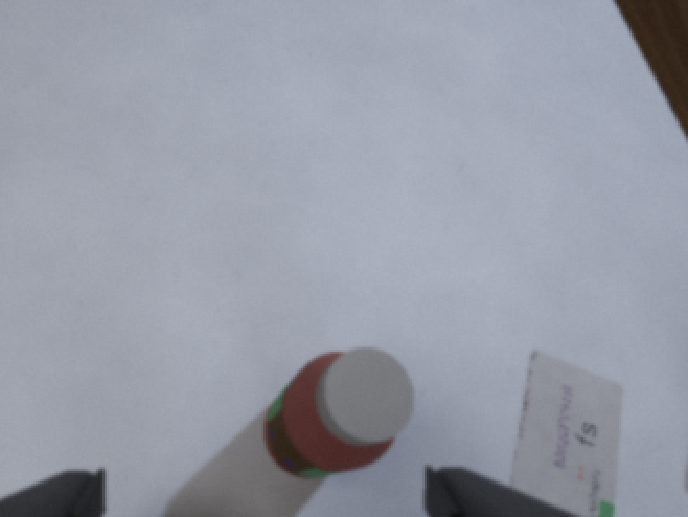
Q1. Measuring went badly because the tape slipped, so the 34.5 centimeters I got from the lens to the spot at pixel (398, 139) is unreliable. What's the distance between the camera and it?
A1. 36.4 centimeters.

